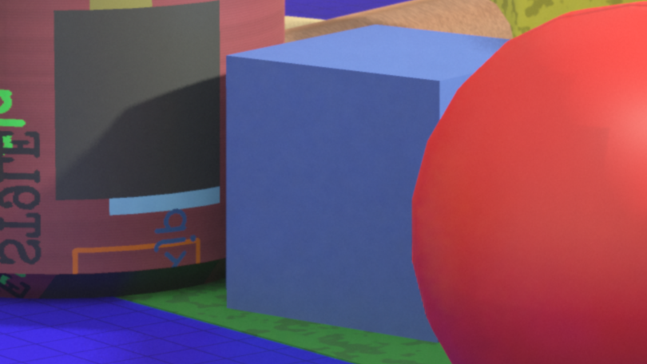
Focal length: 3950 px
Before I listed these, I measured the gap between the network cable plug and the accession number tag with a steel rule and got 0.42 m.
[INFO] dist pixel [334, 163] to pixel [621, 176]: 0.132 m.
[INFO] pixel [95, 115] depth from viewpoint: 0.72 m.
